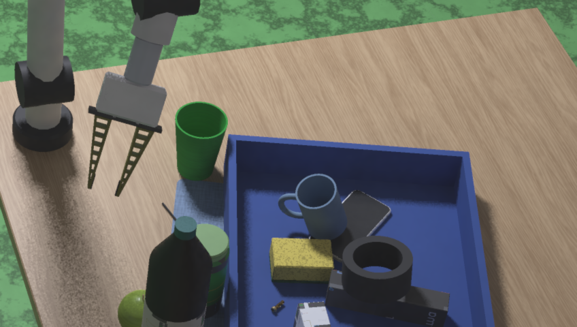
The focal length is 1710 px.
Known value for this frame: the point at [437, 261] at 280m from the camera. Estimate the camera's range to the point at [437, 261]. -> It looks closer to 2.74m, so I'd double-check that 280m.
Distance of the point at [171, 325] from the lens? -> 2.39m
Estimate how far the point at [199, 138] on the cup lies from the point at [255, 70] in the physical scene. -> 0.33m
